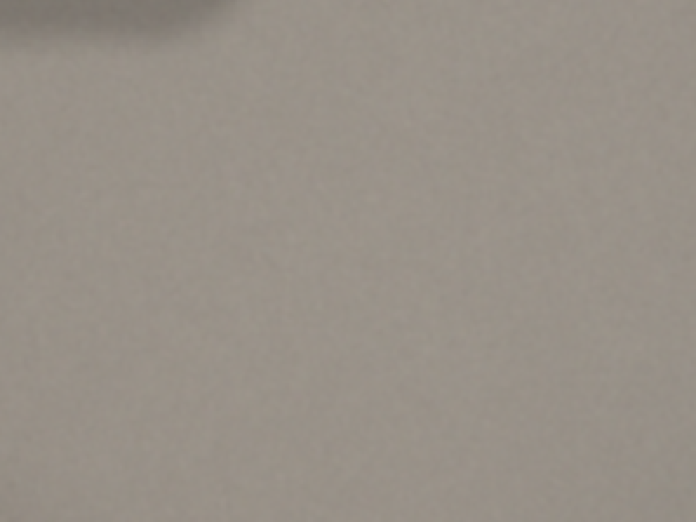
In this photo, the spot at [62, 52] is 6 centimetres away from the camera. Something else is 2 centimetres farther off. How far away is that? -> 8 centimetres
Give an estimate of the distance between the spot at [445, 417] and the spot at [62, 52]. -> 3 centimetres
